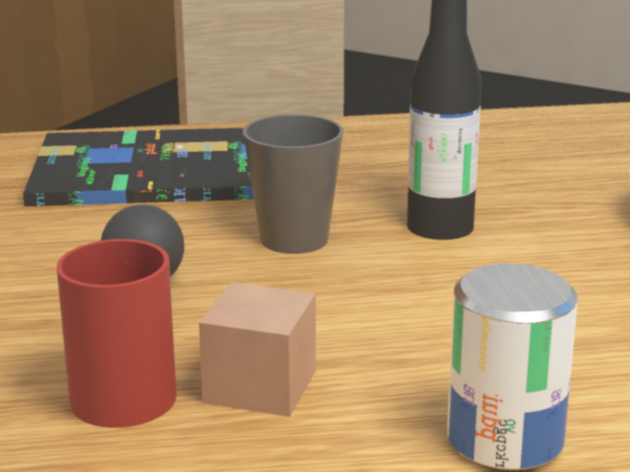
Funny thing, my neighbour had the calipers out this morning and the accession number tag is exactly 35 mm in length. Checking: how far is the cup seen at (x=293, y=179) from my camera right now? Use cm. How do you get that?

Actual span ≈ 12.3 cm
Edge pixels: (292, 114), (292, 253)
Apparent span = 253 - 114 = 139 px
Focal length ≈ 1210 px
Depth = focal length * actual span / apparent span = 1210 * 12.3 / 139 = 107.1 cm
